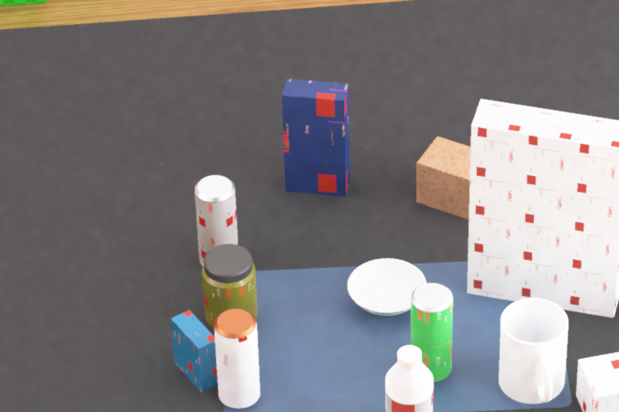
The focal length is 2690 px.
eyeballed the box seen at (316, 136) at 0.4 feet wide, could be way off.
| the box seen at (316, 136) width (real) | 0.3 feet. |
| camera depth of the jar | 11.4 feet. |
